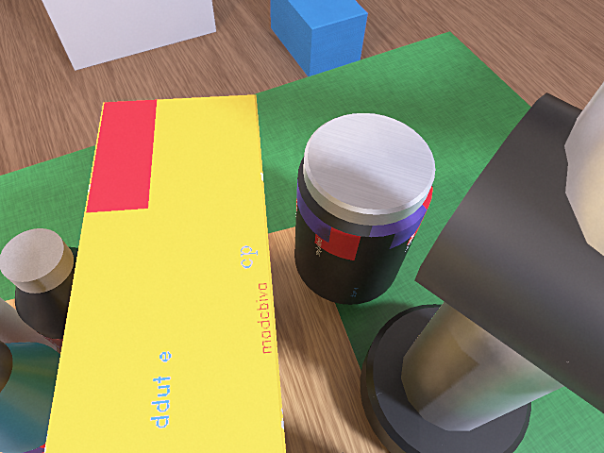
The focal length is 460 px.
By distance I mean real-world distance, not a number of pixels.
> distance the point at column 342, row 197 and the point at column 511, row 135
12.6 cm
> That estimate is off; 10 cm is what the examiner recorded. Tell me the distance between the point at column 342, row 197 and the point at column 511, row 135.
10 cm
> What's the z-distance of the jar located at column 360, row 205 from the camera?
19.9 cm
